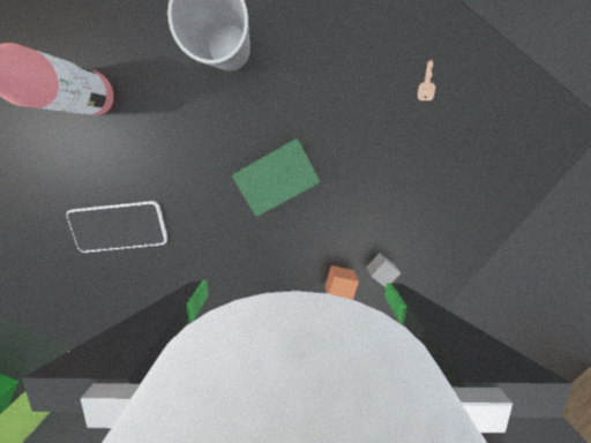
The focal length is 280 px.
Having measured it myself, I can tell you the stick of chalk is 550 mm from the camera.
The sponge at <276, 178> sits 390 mm from the camera.
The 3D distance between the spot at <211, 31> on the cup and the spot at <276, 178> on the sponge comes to 203 mm.
